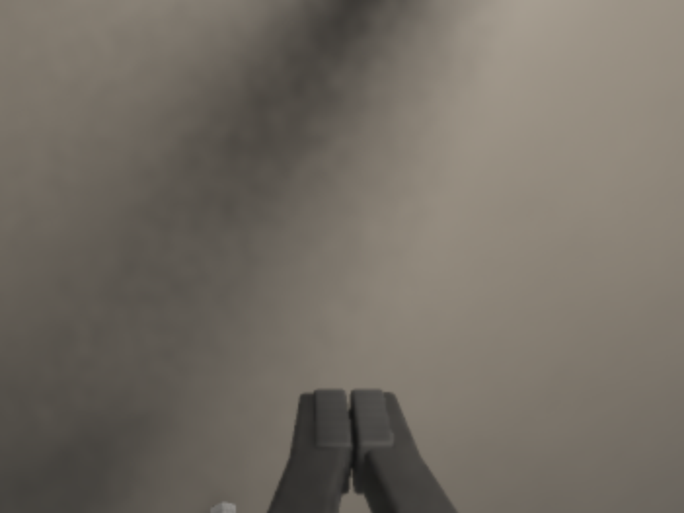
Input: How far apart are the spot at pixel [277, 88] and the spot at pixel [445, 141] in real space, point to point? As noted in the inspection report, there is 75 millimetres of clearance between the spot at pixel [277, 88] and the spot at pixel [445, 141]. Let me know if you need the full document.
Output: 75 millimetres
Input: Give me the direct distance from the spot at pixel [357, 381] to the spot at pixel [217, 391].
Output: Straight line: 75 millimetres.
